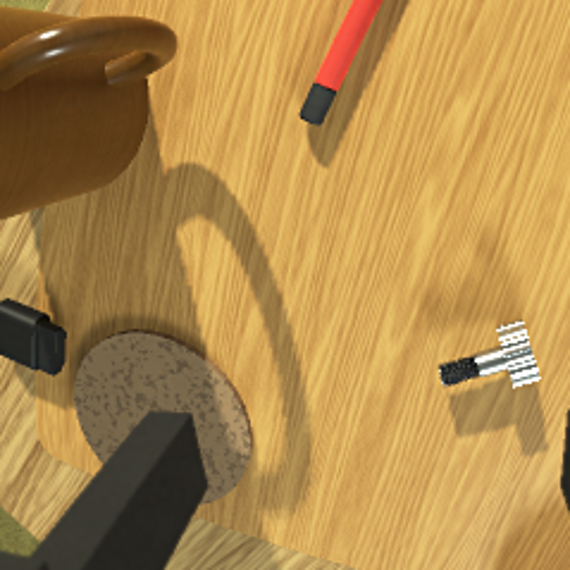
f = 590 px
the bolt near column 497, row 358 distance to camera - 7.9 inches
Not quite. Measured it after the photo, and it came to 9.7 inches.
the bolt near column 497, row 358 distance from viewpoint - 9.7 inches
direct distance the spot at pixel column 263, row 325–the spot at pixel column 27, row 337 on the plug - 5.5 inches
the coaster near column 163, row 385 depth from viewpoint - 12.4 inches
